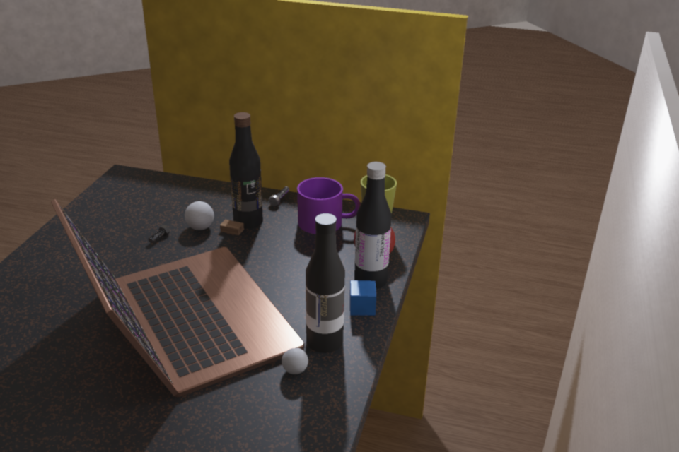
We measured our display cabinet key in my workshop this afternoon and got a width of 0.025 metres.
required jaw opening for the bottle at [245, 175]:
0.06 metres
